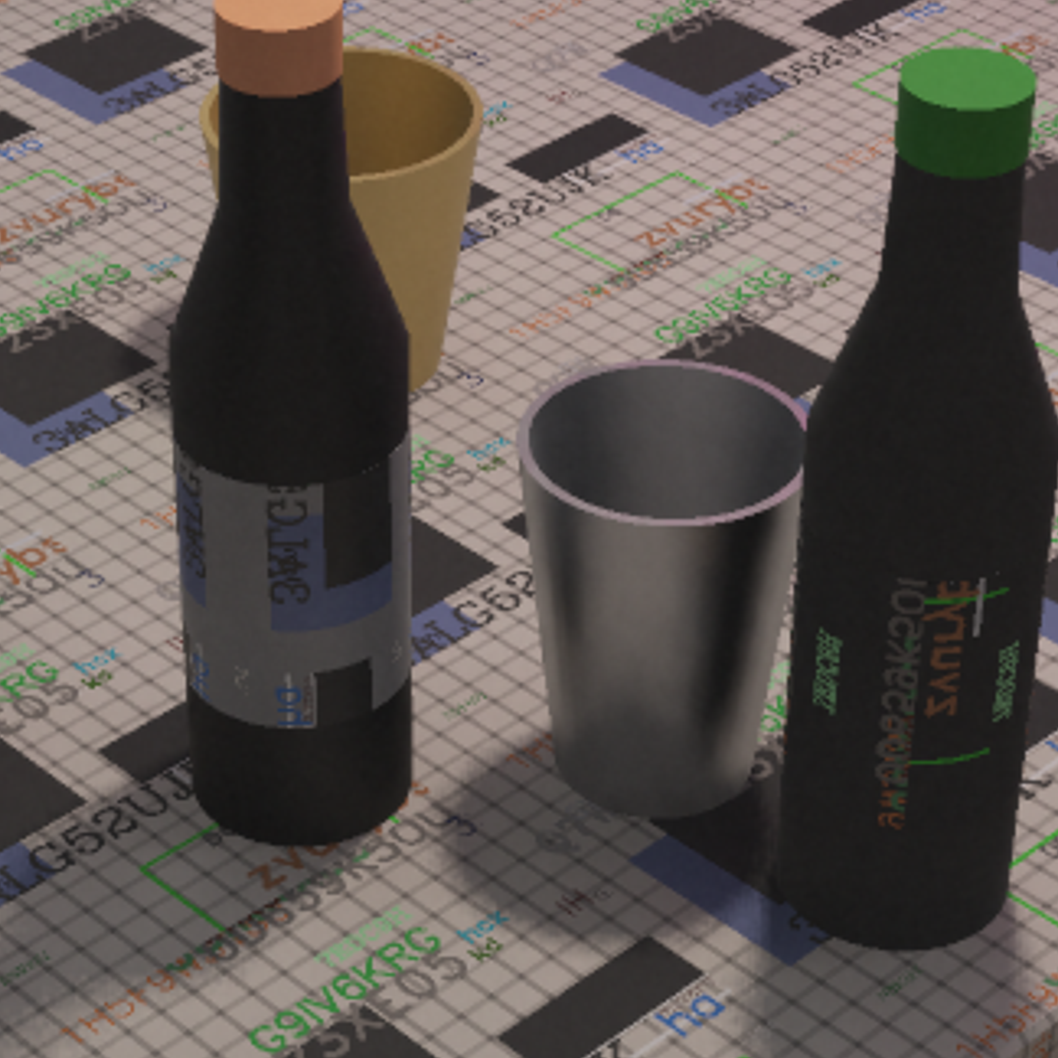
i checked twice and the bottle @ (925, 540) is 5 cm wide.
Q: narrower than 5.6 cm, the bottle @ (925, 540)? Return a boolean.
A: true
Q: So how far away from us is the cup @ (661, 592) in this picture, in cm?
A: approx. 73.9 cm
